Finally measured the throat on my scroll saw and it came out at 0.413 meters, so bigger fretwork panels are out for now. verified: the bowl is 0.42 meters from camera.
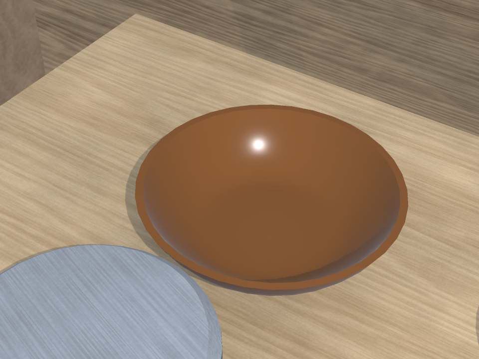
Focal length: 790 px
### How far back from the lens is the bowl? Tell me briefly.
That's 0.42 meters.

